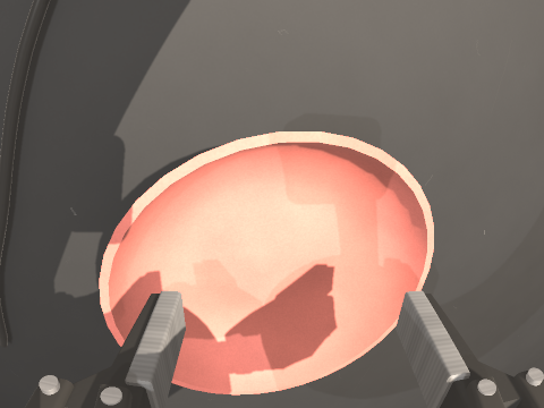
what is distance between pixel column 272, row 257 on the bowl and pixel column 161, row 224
About 4.8 cm.
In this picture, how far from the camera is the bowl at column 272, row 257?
About 14.3 cm.
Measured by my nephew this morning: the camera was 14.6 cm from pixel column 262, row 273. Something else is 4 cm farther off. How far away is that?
18.6 cm.
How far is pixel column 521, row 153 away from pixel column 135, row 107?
About 17.9 cm.
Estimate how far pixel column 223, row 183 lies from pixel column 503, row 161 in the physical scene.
About 13.7 cm.
